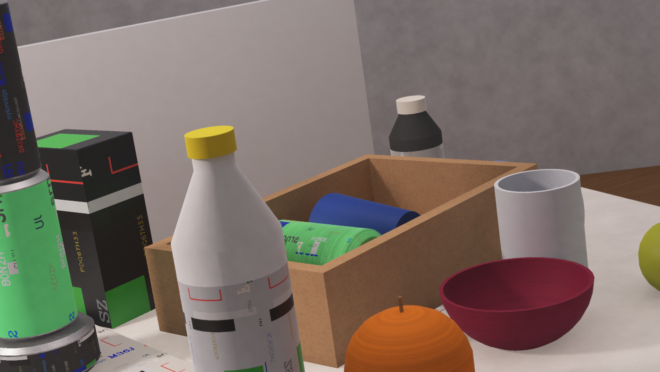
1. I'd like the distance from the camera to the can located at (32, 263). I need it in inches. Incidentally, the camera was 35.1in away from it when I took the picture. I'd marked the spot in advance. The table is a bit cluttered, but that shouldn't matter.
35.1in
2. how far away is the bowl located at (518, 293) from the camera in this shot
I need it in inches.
36.7in
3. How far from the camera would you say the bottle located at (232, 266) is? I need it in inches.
27.6in
